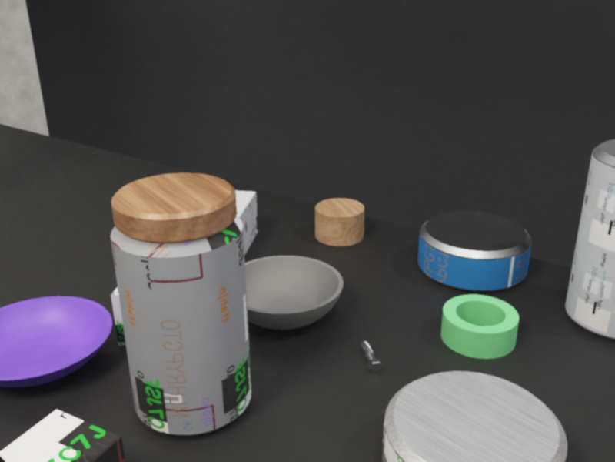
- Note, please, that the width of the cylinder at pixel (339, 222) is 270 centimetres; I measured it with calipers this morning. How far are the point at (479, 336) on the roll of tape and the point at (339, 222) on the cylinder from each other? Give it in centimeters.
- Approx. 18.3 centimetres.
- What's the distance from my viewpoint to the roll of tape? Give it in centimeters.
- Approx. 41.4 centimetres.
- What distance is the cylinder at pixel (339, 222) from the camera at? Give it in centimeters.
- Approx. 56.2 centimetres.
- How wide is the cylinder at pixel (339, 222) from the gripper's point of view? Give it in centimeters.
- That 270 centimetres doesn't fit this picture. I'd estimate 4.2 centimetres.
